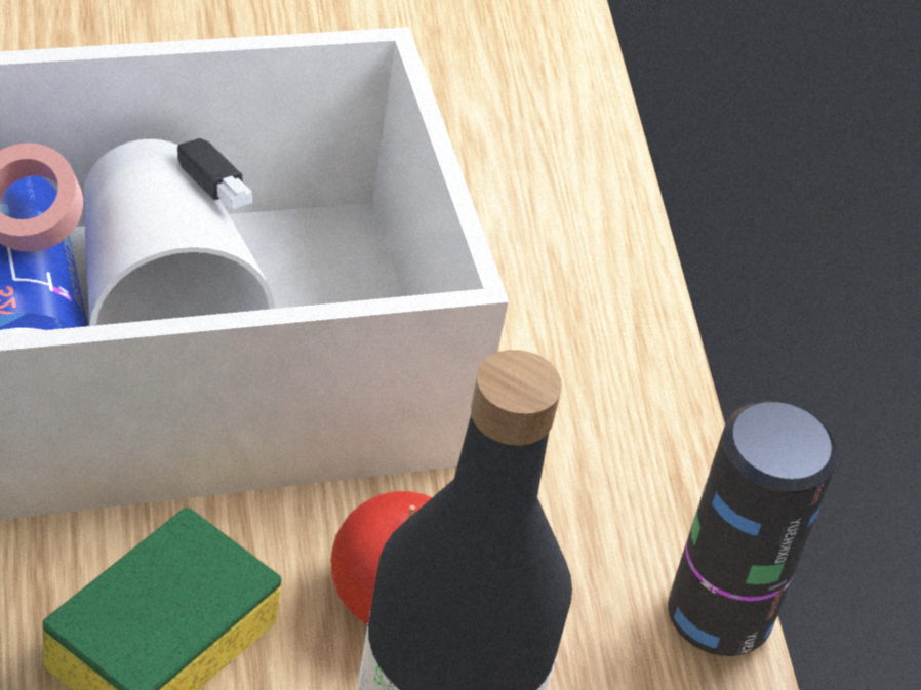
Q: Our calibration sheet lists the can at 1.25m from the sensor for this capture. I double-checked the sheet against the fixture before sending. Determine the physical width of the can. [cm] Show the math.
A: Distance from the camera = 125.0 cm (as stated)
Edges: (697, 509), (803, 548)
Size in pixels = √((803 - 697)² + (548 - 509)²) = 113 px
Focal length ≈ 2300 px
Physical size = distance from the camera × size in pixels / focal length = 125.0 × 113 / 2300 = 6.1 cm
